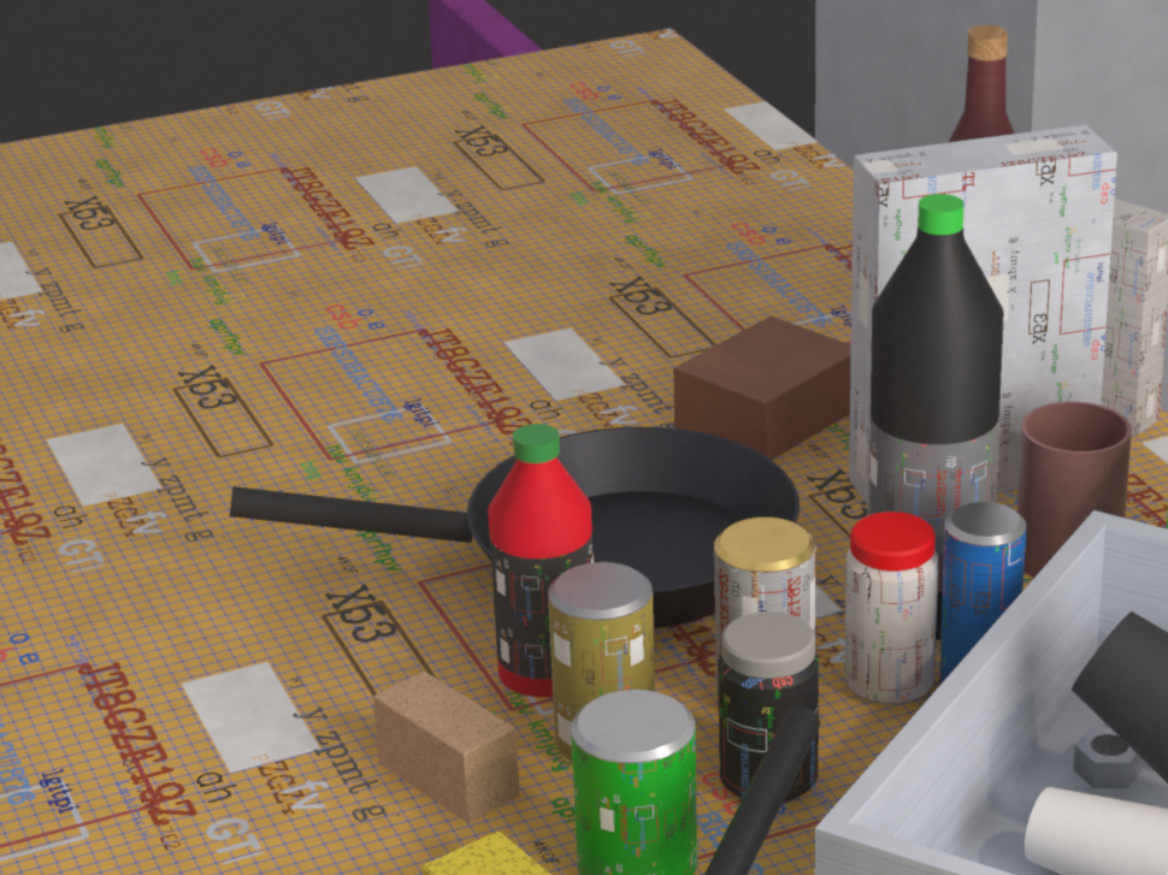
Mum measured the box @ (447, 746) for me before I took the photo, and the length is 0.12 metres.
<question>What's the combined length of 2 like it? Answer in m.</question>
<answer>0.24 metres</answer>
